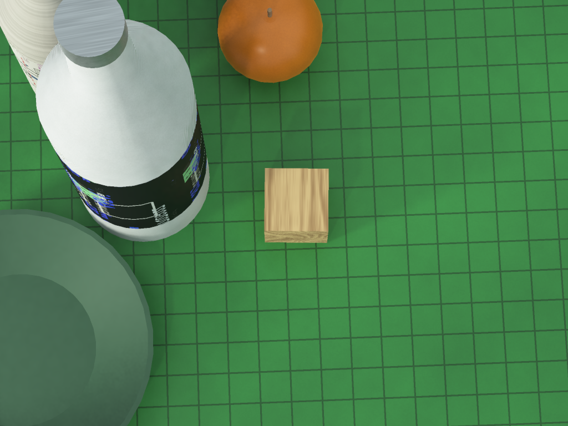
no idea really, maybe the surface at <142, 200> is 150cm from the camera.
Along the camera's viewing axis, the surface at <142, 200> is 94.3cm out.
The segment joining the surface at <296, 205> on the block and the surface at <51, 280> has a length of 14.8cm.
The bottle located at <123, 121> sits 84cm from the camera.
